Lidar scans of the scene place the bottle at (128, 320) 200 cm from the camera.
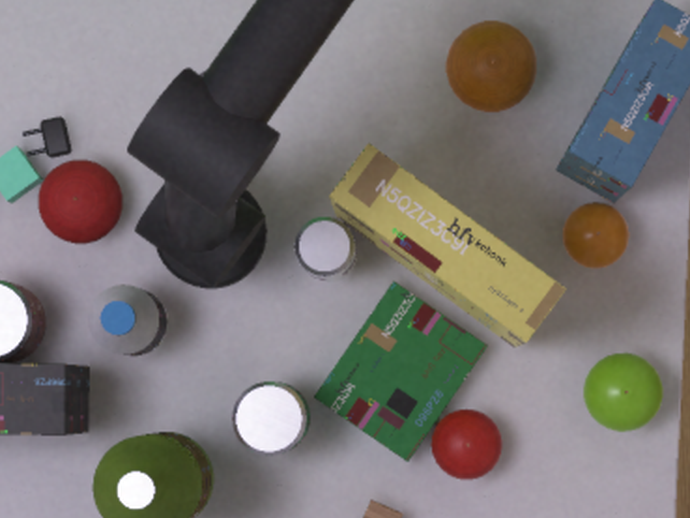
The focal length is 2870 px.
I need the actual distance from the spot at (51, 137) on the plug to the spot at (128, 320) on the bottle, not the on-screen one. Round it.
Taking depth into account, the spot at (51, 137) on the plug and the spot at (128, 320) on the bottle are 19 cm apart.
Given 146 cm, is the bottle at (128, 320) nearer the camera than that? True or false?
false
